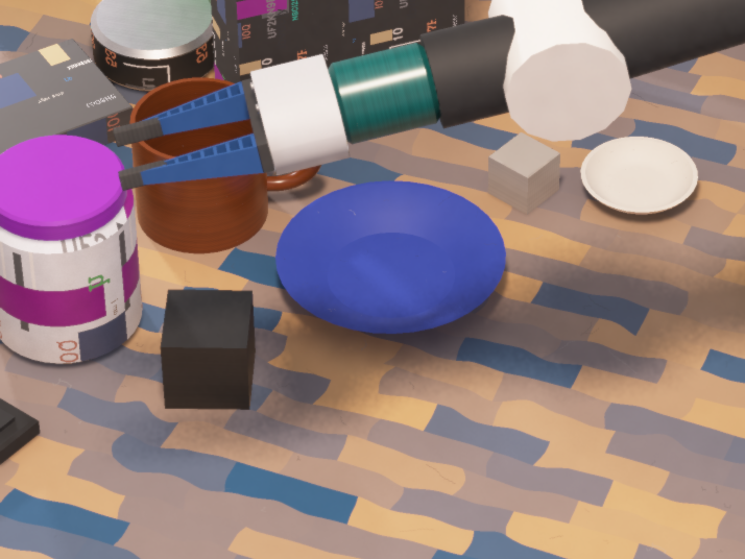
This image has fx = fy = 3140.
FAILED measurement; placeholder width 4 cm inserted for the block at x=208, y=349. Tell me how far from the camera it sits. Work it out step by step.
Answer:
Physical size: about 5.5 cm
Edge pixels: (161, 348), (254, 350)
Size in pixels = sqrt((254 - 161)^2 + (350 - 348)^2) = 93 px
Distance from the camera = focal length * physical size / size in pixels = 3140 * 5.5 / 93 = 185.7 cm
